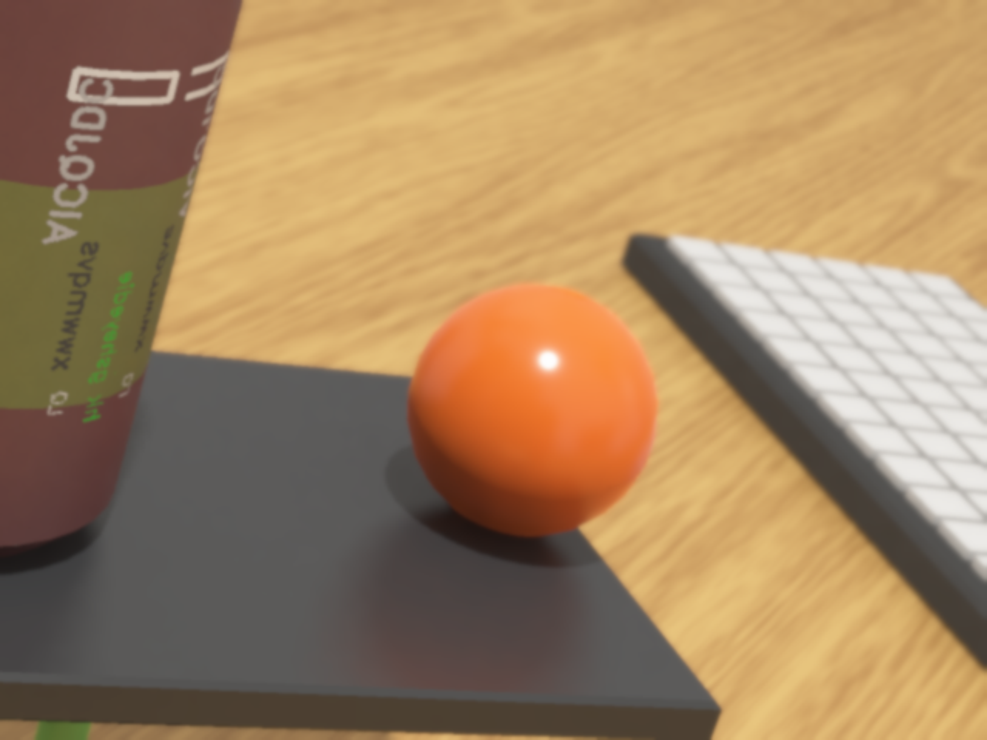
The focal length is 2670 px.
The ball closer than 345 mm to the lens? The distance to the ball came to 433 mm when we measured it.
No

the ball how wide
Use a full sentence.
In reality, the ball is 42 mm wide.

